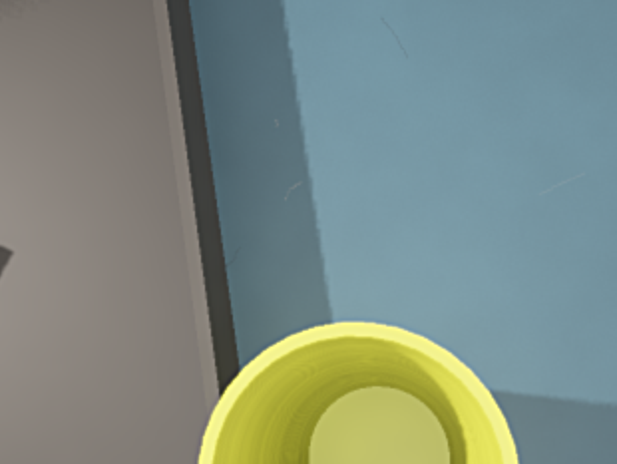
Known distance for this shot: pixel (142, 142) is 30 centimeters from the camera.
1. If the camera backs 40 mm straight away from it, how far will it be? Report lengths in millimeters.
340 mm
